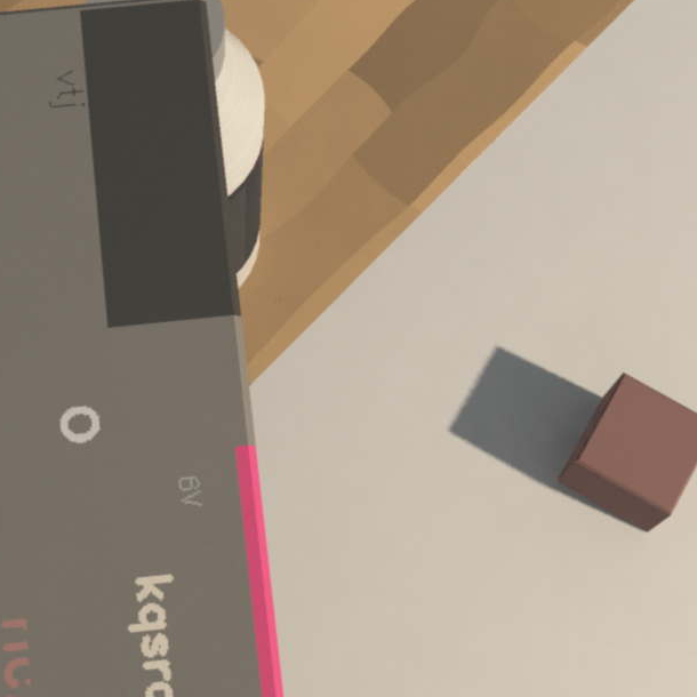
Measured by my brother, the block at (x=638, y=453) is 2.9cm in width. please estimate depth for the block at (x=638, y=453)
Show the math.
Actual size = 2.9 cm, as given
Edges: (587, 426), (688, 481)
Apparent size = sqrt((688 - 587)^2 + (481 - 426)^2) = 115 px
Focal length ≈ 1710 px
Depth = focal length * actual size / apparent size = 1710 * 2.9 / 115 = 43.1 cm
